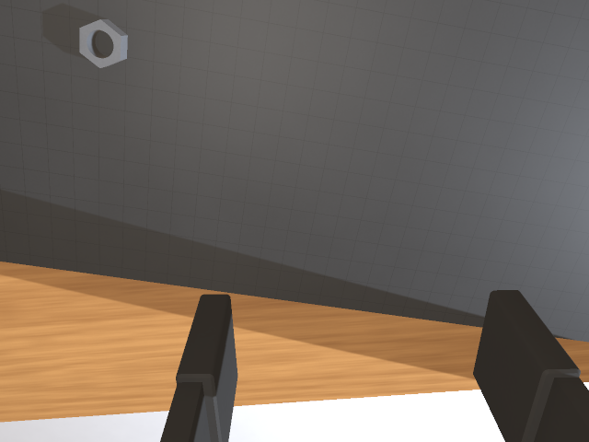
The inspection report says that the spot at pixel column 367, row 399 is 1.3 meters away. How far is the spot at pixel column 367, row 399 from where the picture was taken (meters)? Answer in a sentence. Relative to the camera, the spot at pixel column 367, row 399 sits at a depth of 1.3m.
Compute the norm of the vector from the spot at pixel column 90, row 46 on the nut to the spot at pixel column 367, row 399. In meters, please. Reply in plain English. Straight-line distance, the spot at pixel column 90, row 46 on the nut to the spot at pixel column 367, row 399: 1.291m.
